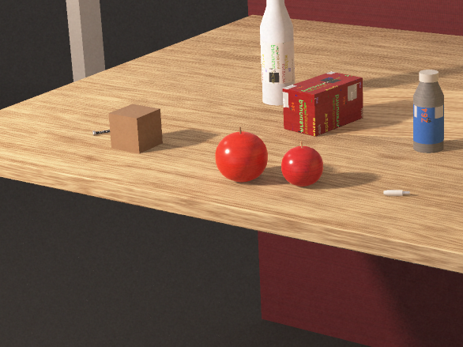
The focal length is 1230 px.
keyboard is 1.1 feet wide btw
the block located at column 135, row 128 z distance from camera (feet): 6.5
